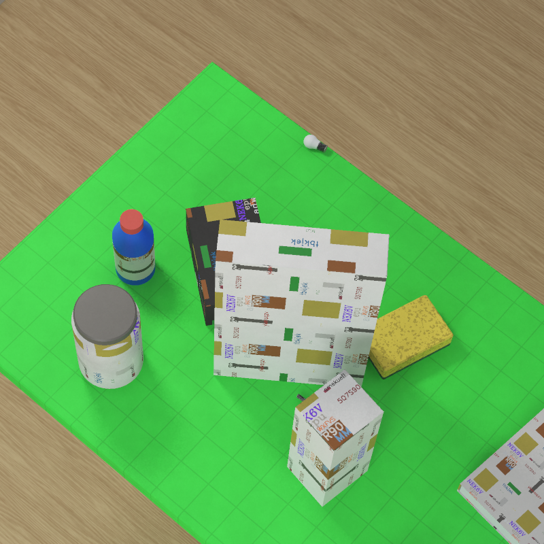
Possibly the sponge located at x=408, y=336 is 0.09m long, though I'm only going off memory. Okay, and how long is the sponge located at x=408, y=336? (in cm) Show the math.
Depth ≈ 206.5 cm
Edges: (368, 355), (441, 317)
Span in the image = √((441 - 368)² + (355 - 317)²) = 82 px
Focal length ≈ 1580 px
Real span = depth × span in the image / focal length = 206.5 × 82 / 1580 = 10.7 cm
